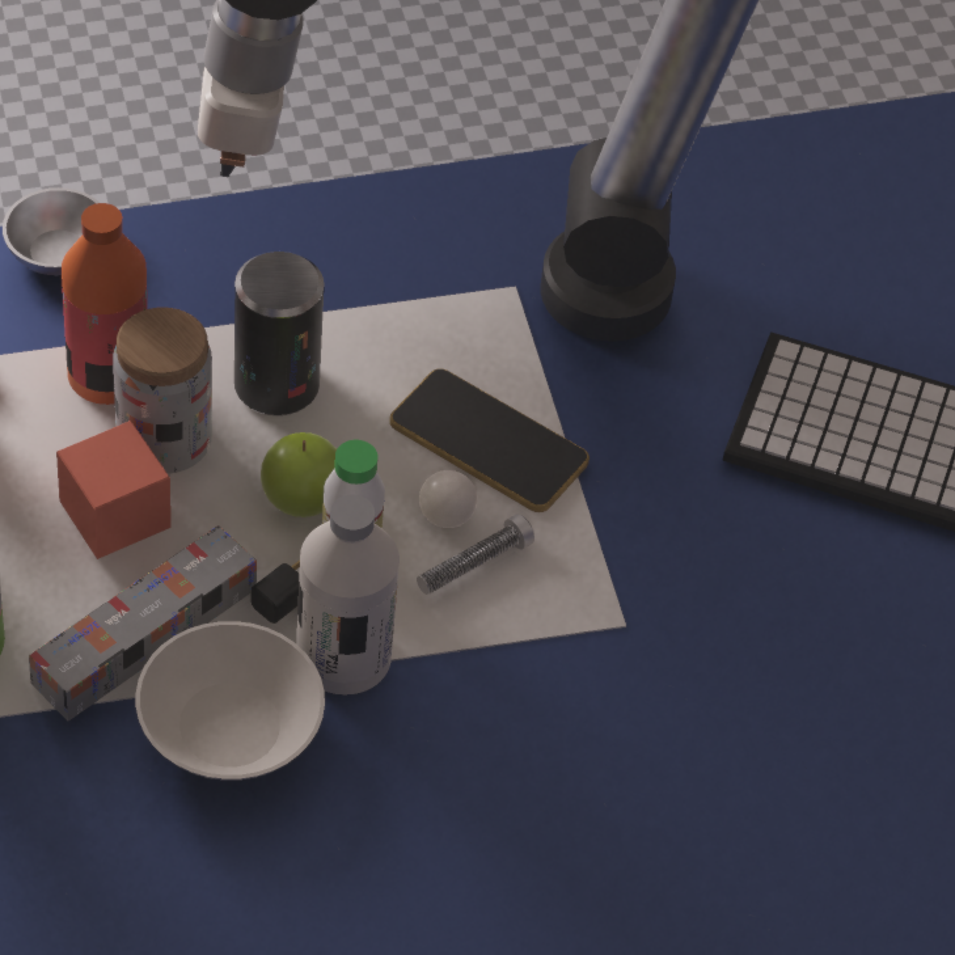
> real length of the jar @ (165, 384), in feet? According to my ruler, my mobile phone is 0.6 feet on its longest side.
0.4
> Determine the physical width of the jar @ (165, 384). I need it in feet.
0.2
